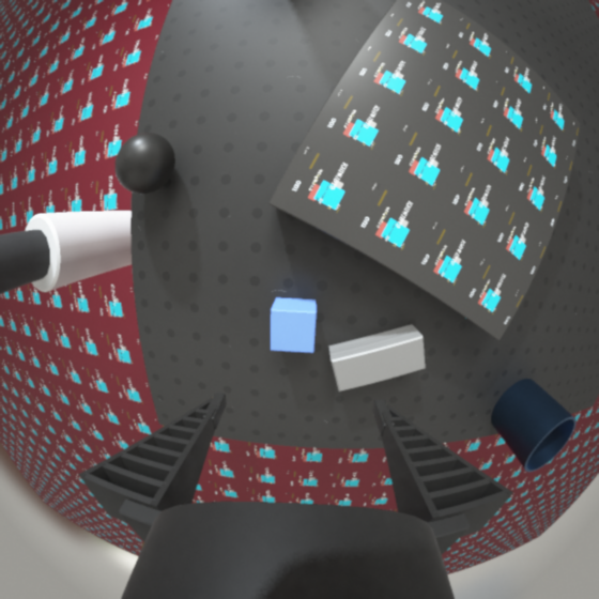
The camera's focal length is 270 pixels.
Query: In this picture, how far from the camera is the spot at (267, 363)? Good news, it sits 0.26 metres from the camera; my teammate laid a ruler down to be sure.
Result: 0.26 metres.
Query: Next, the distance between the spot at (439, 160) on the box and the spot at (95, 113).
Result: Around 1.49 metres.
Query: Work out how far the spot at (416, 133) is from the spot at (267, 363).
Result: Around 0.24 metres.
